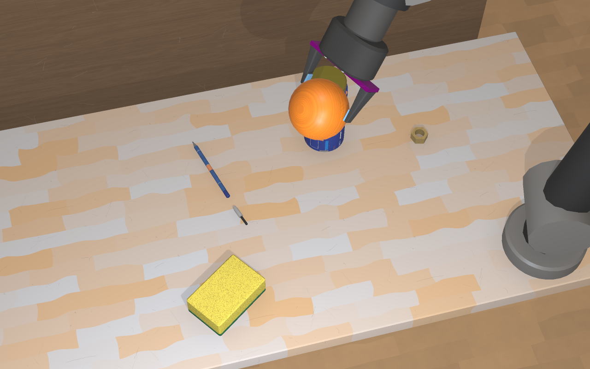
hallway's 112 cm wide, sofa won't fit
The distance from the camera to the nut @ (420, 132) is 160.8 cm.
